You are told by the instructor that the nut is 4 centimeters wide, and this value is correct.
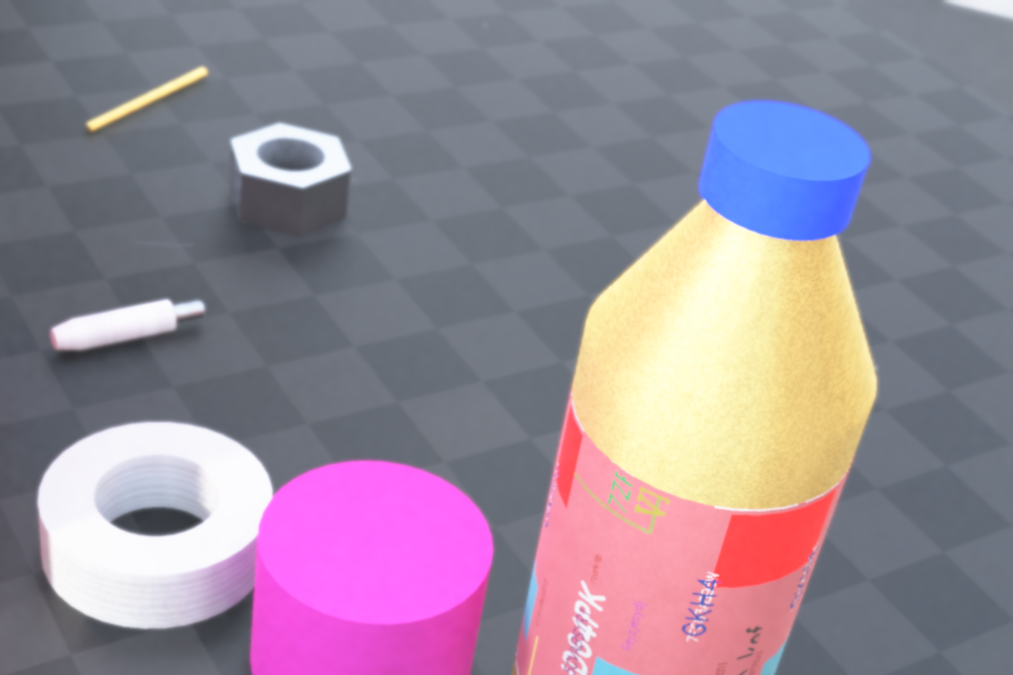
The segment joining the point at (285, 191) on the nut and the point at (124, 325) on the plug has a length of 8 centimeters.
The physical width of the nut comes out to 4 centimeters.
